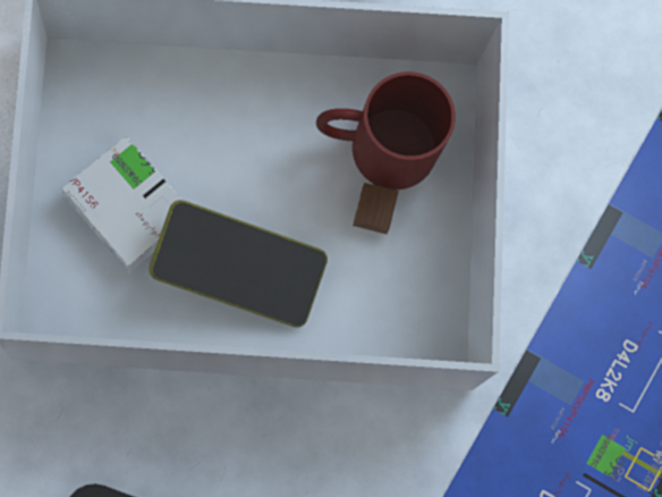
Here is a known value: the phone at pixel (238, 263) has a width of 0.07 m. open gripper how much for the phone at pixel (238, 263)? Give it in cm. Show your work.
Physical size = 7.0 cm (given)
So the width is 7.0 cm.
